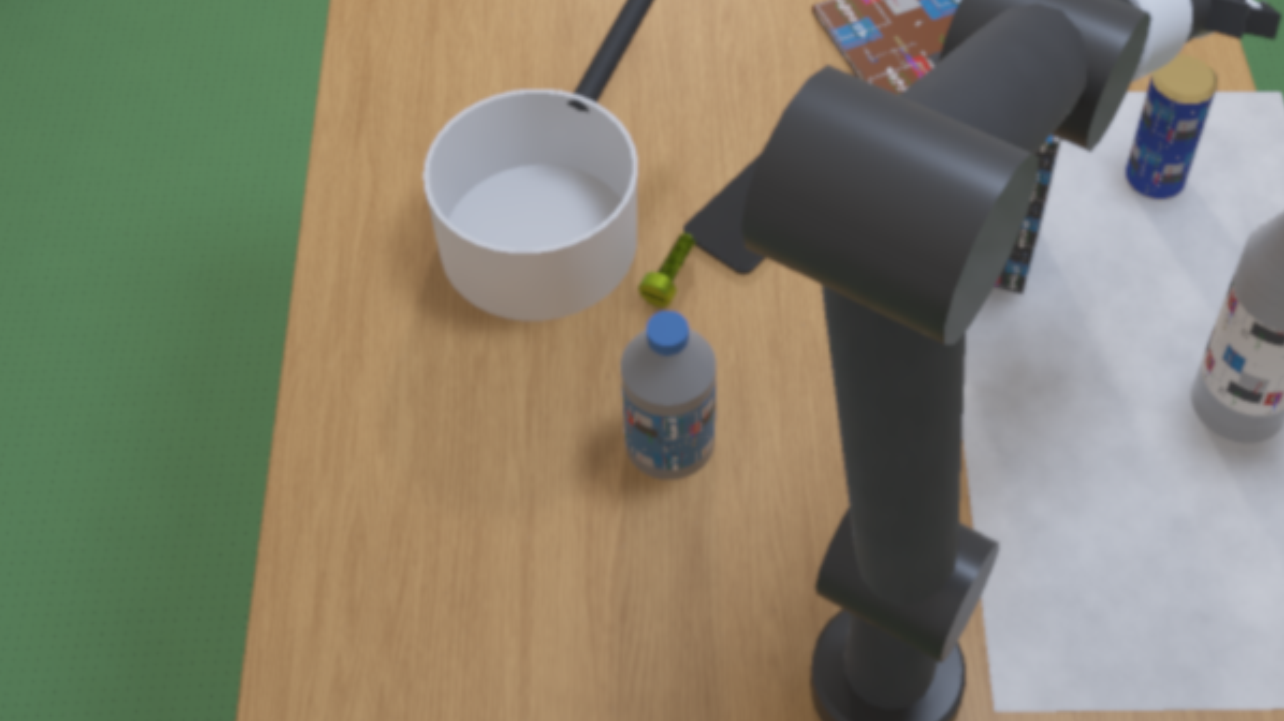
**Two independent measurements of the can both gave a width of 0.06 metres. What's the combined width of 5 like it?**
0.3 metres

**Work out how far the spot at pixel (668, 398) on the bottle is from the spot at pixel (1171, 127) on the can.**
~0.56 metres

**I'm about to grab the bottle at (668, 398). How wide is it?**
~0.07 metres

